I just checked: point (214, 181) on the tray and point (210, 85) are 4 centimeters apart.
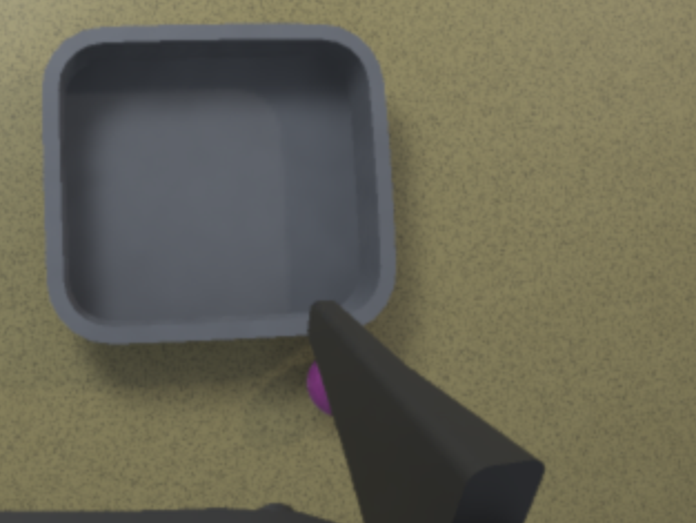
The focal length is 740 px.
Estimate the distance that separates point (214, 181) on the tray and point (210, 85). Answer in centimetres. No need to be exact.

It comes to 4 centimeters.

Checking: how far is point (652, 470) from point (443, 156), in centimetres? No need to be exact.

I get 20 centimeters.

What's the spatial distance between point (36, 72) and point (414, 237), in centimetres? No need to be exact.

I get 18 centimeters.

